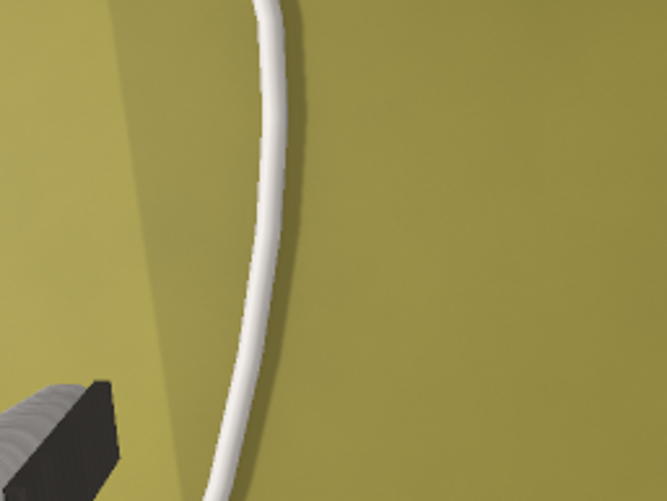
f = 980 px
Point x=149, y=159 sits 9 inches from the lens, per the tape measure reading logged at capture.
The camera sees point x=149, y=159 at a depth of 9 inches.
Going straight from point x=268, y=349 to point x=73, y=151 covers 2.5 inches.
